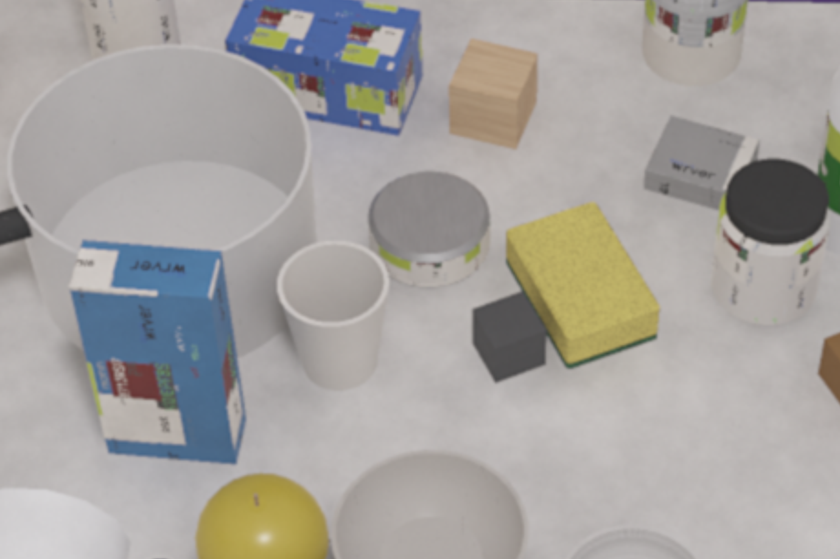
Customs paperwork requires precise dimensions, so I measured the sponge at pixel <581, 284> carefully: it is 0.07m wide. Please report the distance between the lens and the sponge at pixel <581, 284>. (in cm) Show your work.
Physical size = 7.0 cm (given)
Opposite edges: (535, 310), (628, 257)
Size in pixels = sqrt((628 - 535)^2 + (310 - 257)^2) = 107 px
Focal length: about 2220 px
Depth = focal length * physical size / size in pixels = 2220 * 7.0 / 107 = 145.2 cm
